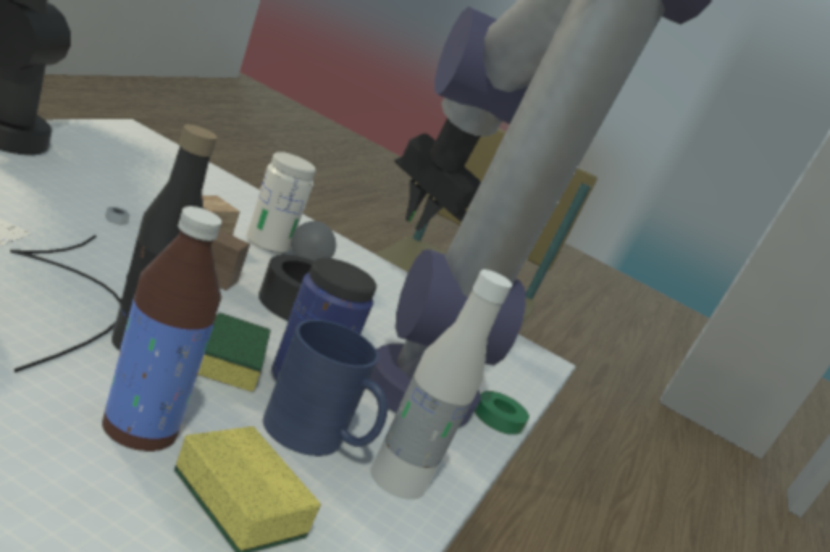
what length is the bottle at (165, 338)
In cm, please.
21.4 centimeters
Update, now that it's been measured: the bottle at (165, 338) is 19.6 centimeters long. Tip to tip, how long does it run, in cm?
19.6 centimeters
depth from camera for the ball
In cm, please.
105.3 centimeters
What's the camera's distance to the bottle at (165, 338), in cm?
58.5 centimeters
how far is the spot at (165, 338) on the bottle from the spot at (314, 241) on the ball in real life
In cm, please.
49.6 centimeters
